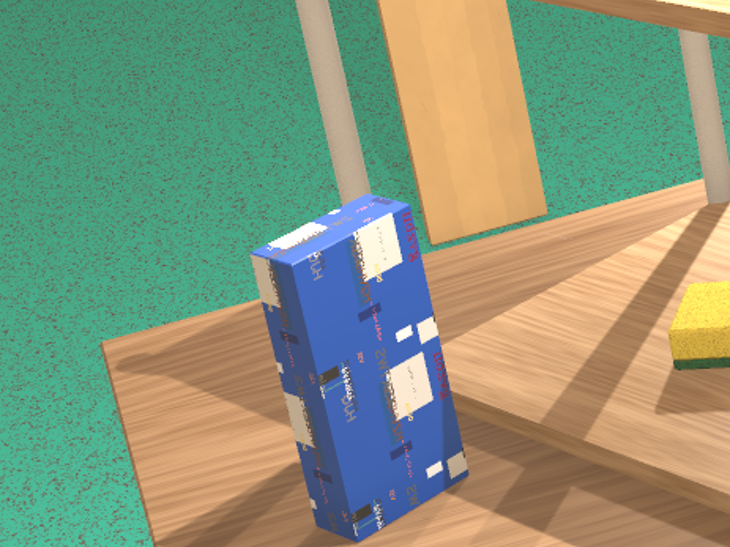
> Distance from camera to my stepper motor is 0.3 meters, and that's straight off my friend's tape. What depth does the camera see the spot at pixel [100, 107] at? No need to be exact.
5.1 meters
